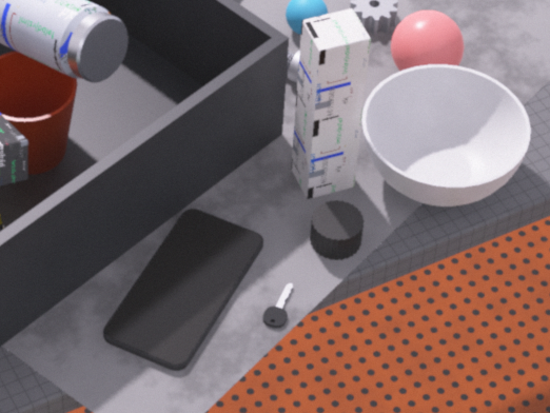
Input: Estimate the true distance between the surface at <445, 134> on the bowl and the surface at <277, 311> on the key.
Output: 0.8 ft
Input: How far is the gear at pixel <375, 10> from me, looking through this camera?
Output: 5.9 ft
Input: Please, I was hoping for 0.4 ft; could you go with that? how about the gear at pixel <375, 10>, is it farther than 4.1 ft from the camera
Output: yes
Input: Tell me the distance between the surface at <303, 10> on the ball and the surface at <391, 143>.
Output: 0.5 ft
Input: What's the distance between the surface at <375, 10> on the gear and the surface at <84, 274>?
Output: 1.3 ft
